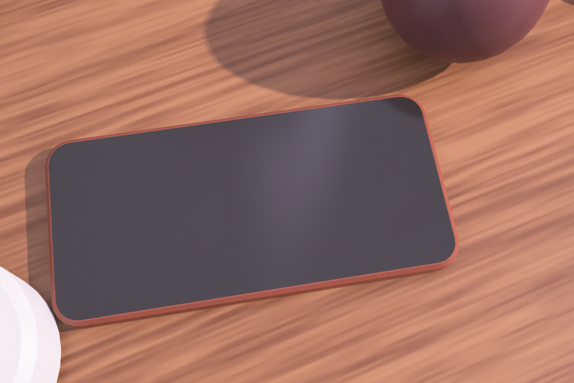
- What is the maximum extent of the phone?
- 15.8 centimetres
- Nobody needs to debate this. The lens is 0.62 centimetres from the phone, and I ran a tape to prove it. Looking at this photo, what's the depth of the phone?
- Roughly 26.8 centimetres. The 0.62 centimetres figure must have the wrong number or unit.
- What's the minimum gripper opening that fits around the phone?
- 7.7 centimetres
